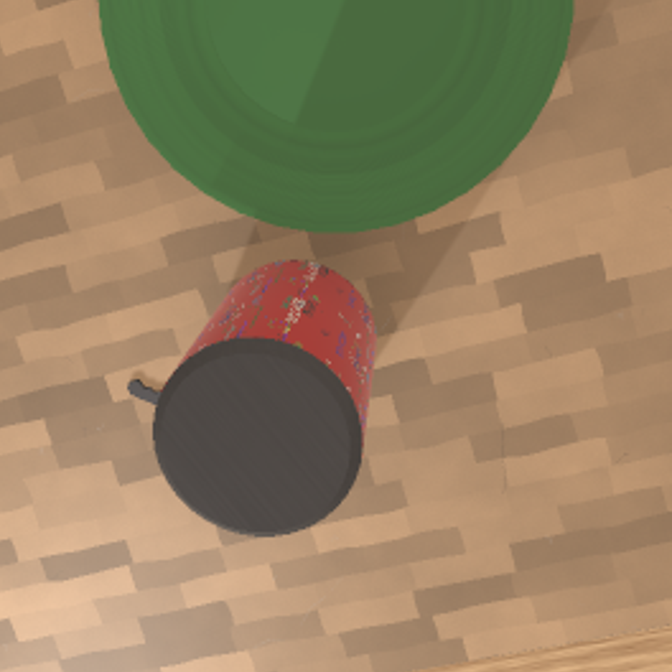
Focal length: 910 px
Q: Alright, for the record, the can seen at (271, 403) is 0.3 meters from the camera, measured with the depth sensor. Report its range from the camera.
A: 0.3 meters
